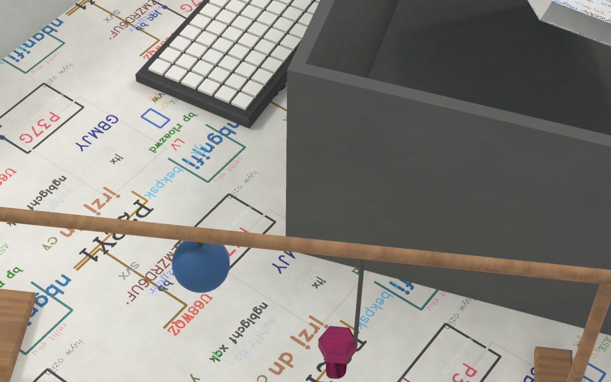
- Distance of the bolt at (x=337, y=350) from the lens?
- Around 34.9 inches.
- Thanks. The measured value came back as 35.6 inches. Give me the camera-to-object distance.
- 35.6 inches.
